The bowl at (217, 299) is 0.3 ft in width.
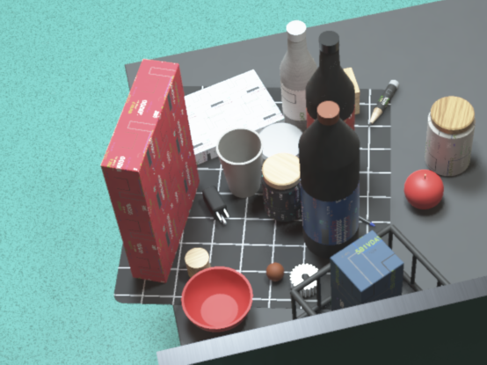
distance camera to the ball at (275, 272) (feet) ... 5
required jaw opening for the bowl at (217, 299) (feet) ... 0.3
